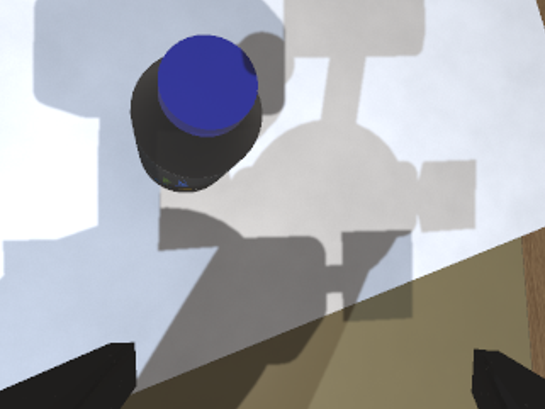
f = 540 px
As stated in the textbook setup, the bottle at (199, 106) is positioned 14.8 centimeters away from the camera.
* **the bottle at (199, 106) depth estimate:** 14.8 centimeters
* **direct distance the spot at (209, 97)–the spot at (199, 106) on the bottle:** 0.4 centimeters
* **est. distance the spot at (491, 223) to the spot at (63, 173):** 22.8 centimeters
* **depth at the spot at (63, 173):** 26.2 centimeters
